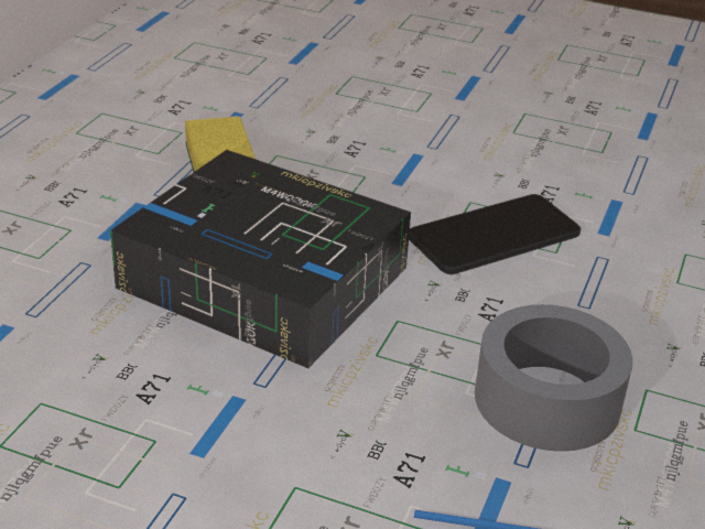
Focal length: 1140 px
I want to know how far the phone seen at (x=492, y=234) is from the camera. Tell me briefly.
The depth at the phone seen at (x=492, y=234) is 1012mm.

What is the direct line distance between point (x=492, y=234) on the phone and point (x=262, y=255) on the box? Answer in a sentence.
From point (x=492, y=234) on the phone to point (x=262, y=255) on the box it is 235mm.

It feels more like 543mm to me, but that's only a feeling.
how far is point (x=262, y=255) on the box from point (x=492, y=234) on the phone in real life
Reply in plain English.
Straight-line distance, point (x=492, y=234) on the phone to point (x=262, y=255) on the box: 235mm.

